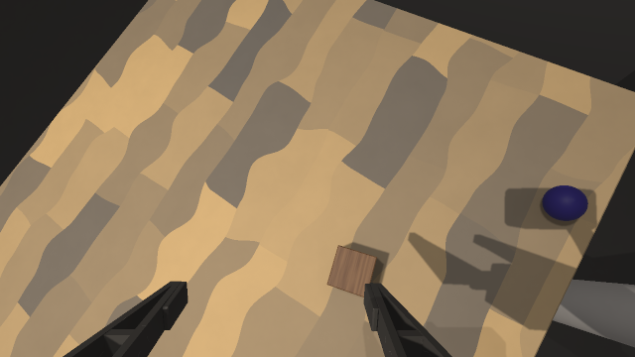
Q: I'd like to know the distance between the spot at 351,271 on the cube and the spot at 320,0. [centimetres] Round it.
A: About 43cm.
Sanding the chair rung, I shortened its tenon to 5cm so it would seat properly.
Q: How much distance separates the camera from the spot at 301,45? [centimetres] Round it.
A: About 48cm.
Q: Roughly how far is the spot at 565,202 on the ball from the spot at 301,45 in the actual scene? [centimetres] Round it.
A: About 41cm.
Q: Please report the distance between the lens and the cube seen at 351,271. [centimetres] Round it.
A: About 33cm.
